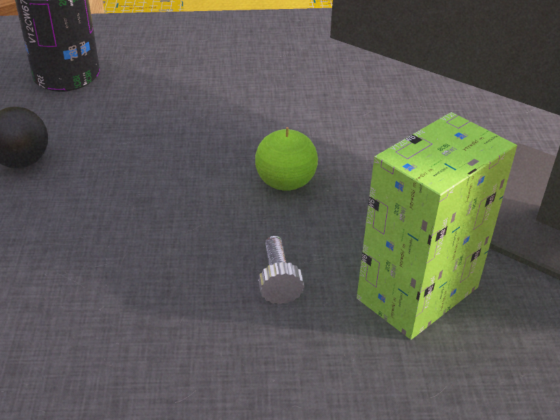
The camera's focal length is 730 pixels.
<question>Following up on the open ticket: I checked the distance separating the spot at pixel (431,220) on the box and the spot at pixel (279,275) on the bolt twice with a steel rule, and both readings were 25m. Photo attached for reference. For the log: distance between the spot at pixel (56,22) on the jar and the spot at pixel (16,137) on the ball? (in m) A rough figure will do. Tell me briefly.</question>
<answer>About 0.18m.</answer>
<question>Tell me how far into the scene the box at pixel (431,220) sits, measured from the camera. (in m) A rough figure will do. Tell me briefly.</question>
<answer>Approximately 0.53m.</answer>
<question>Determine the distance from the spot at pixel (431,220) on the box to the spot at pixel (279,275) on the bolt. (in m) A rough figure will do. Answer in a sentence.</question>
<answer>25m can't be right. It looks like about 0.15m.</answer>
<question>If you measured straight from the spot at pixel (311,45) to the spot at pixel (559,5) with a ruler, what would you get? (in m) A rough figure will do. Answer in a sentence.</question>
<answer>I get 0.43m.</answer>
